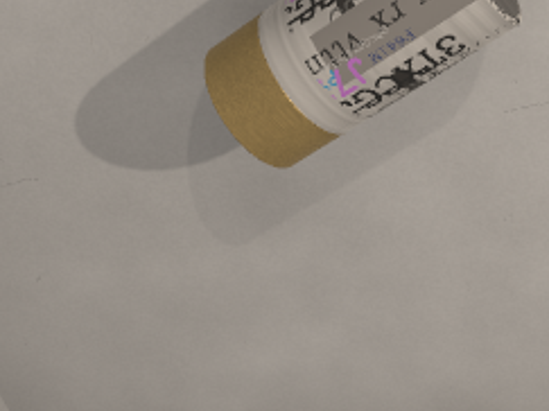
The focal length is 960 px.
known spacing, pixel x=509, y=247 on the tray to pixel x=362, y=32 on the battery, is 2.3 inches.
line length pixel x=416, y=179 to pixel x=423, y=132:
0.4 inches
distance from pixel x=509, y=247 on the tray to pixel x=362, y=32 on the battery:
2.3 inches
